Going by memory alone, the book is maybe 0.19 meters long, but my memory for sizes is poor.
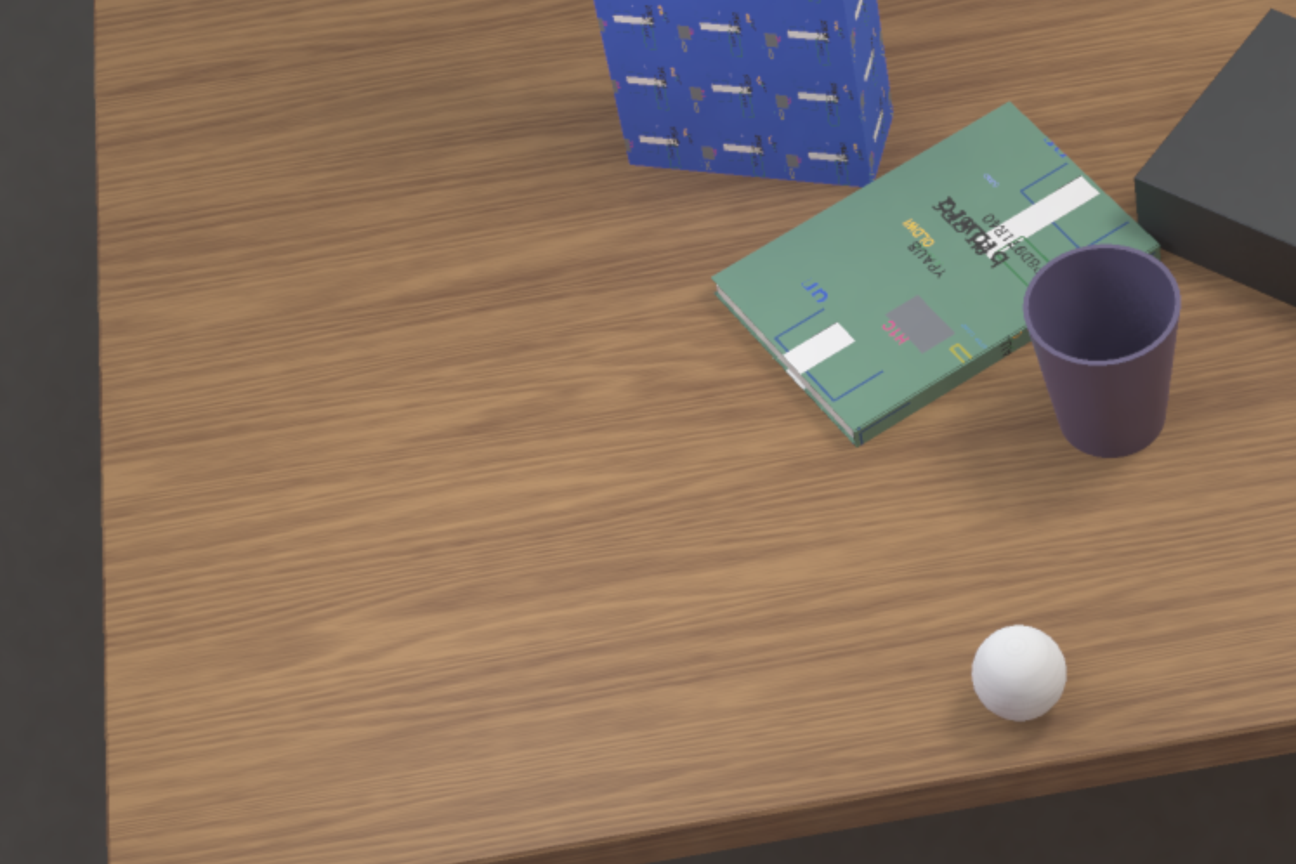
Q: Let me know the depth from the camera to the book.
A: About 2.42 meters.
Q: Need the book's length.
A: About 0.22 meters.
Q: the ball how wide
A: About 0.05 meters.
